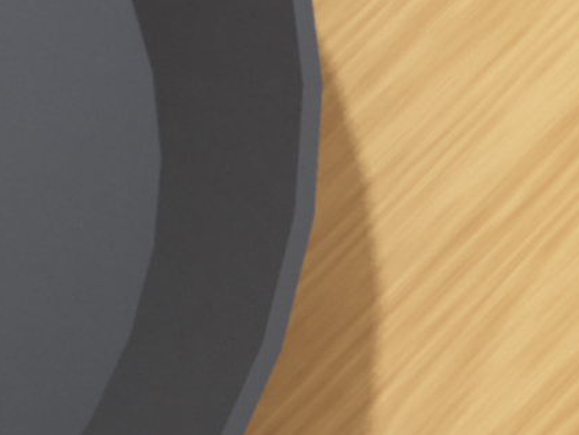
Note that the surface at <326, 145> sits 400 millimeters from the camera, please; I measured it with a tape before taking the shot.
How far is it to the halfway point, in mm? 200 millimeters.
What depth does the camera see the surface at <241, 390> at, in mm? 323 millimeters.
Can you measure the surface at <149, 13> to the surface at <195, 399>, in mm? 108 millimeters.
